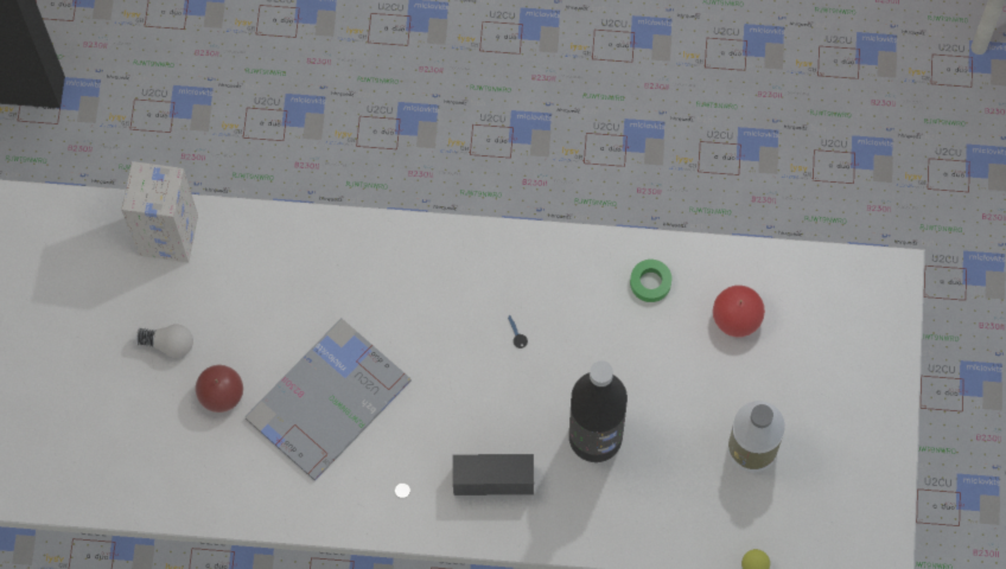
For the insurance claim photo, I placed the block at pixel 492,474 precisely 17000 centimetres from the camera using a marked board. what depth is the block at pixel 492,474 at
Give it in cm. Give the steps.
17000 centimetres can't be right, so I'll go by the picture.
Real size ~ 5.8 cm
Edge pixels: (493, 454), (493, 494)
Apparent size = 494 - 454 = 40 px
Focal length ~ 2710 px
Distance from the camera = focal length * real size / apparent size = 2710 * 5.8 / 40 = 392.9 cm
